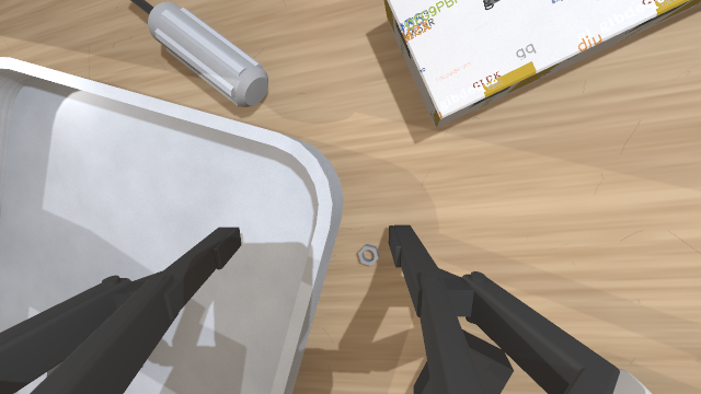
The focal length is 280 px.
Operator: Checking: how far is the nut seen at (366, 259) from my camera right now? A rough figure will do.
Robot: Its depth is about 0.15 m.
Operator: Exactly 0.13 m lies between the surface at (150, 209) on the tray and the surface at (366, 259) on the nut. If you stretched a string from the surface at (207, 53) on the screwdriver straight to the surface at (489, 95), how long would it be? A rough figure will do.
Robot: Straight line: 0.12 m.
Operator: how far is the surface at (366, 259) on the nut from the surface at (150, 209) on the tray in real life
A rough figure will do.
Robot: 0.13 m
